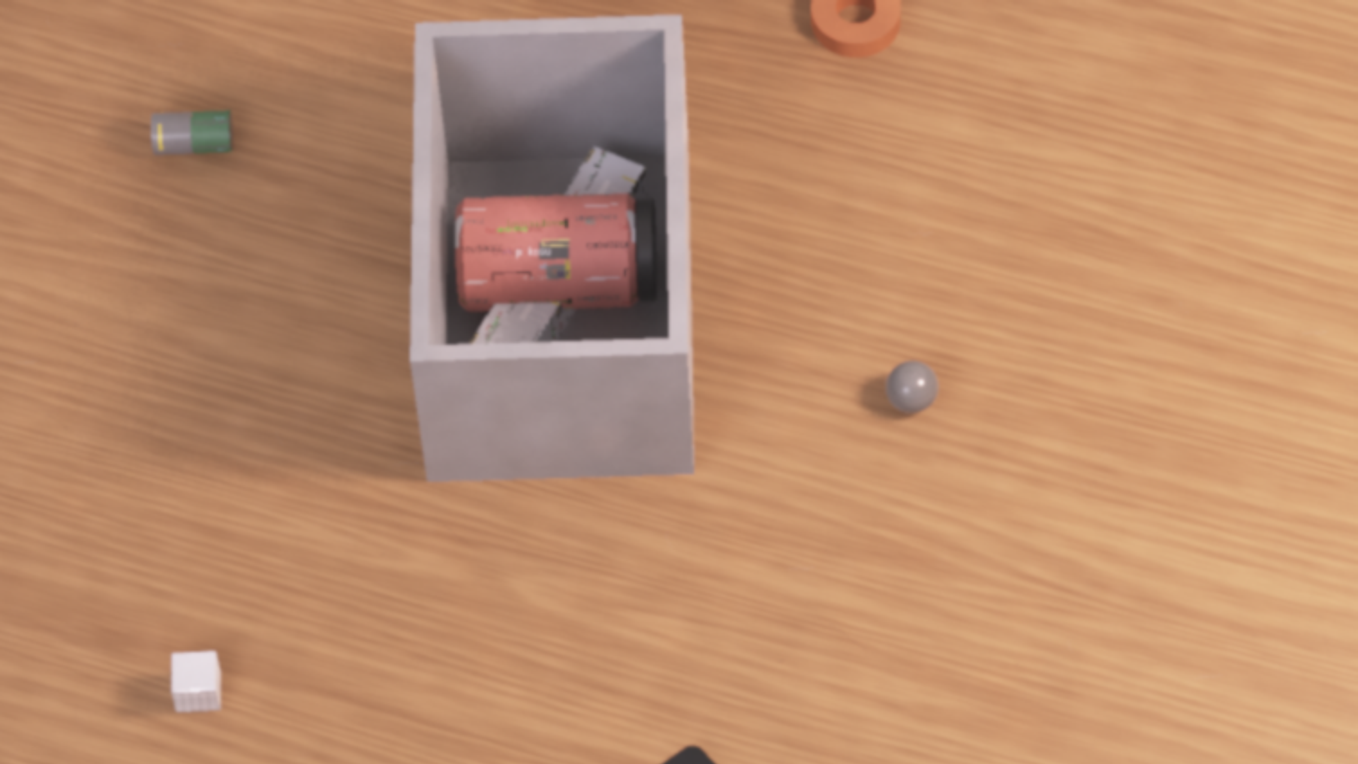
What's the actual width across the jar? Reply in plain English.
Edge to edge, the jar spans 0.08 meters.
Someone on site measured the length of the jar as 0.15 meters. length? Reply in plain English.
Along its longest axis, the jar measures 0.15 meters.
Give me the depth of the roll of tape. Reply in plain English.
The roll of tape is at a depth of 4.08 meters.
